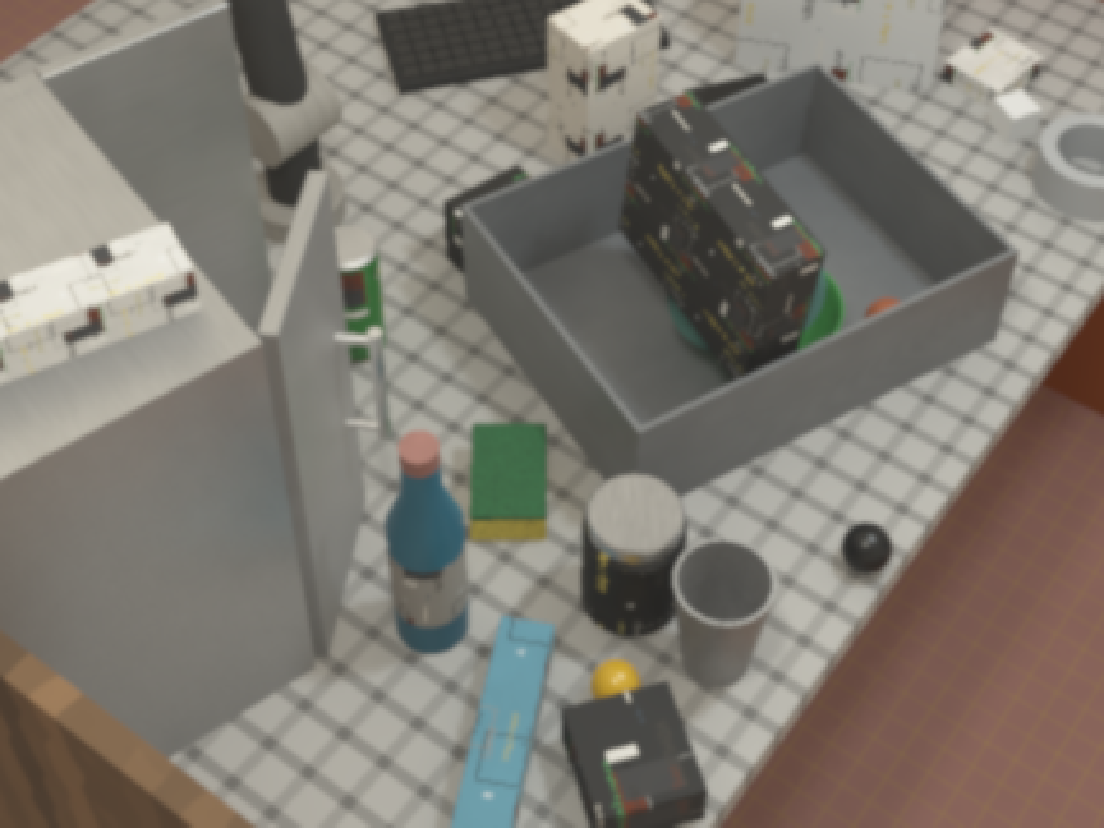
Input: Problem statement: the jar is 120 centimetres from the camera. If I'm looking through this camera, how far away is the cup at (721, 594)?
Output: 125 centimetres
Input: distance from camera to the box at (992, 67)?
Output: 167 centimetres
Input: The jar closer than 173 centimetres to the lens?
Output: Yes
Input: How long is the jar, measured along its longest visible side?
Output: 11 centimetres
